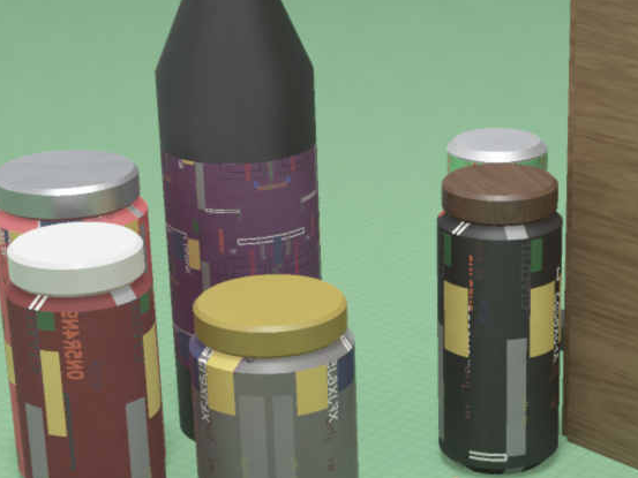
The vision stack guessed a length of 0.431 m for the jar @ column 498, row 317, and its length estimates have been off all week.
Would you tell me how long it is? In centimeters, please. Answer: Approximately 15 cm.
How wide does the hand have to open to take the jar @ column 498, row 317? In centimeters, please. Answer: That'd be about 5.8 cm.
